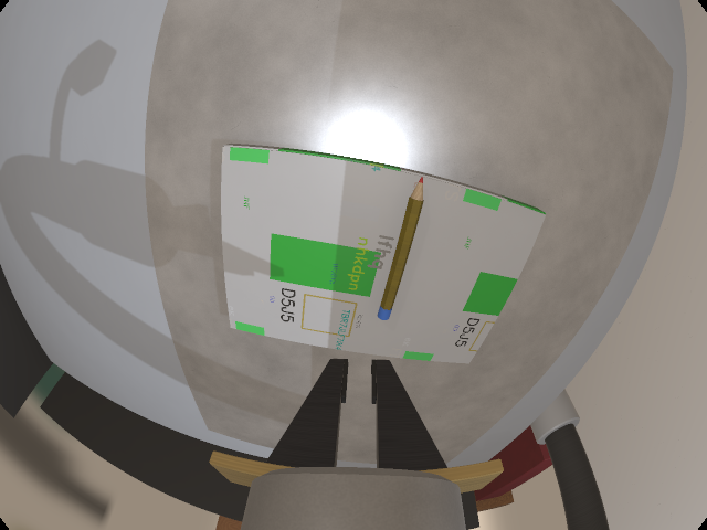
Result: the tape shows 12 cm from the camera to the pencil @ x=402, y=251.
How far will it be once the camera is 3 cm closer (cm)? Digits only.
9
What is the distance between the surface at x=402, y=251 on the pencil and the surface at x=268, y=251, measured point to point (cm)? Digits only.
6.5
